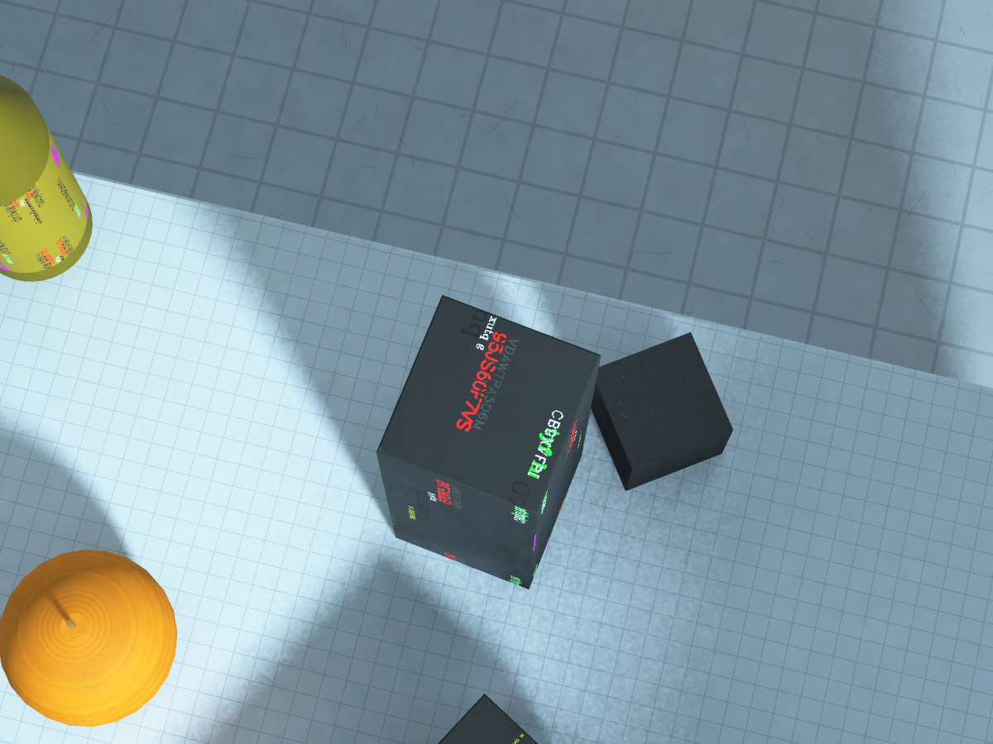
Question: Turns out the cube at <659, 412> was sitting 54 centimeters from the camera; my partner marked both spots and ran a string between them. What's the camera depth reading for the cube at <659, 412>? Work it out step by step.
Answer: Distance = 54.0 cm (your figure)
No estimate is needed, so the answer is 54.0 cm.
